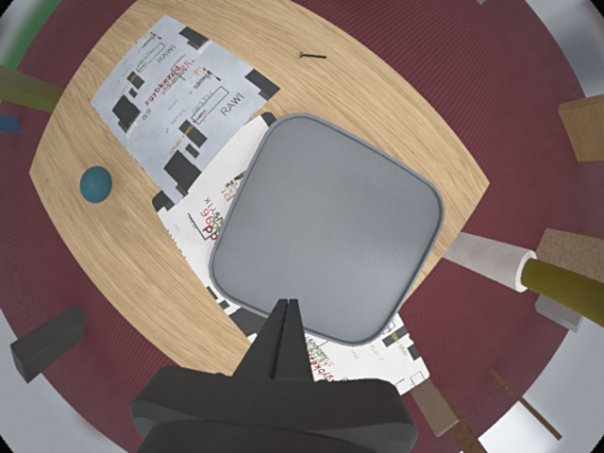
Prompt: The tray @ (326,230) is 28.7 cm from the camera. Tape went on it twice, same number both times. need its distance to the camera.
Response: 28.7 cm

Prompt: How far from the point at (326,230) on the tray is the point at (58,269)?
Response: 220.5 cm

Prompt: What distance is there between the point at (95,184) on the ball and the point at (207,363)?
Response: 33 cm

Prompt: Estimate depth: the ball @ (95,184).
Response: 22.2 cm

